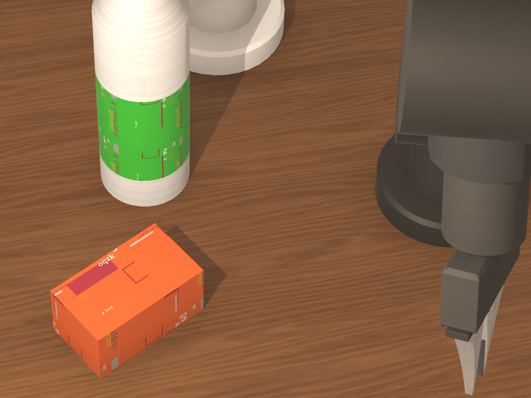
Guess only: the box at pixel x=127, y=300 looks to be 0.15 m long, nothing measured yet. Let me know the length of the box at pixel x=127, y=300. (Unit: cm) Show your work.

Depth: about 176.9 cm
Endpoints: (65, 341), (190, 256)
Apparent size = sqrt((190 - 65)^2 + (341 - 256)^2) = 151 px
Focal length: about 1930 px
True size = depth * apparent size / focal length = 176.9 * 151 / 1930 = 13.8 cm
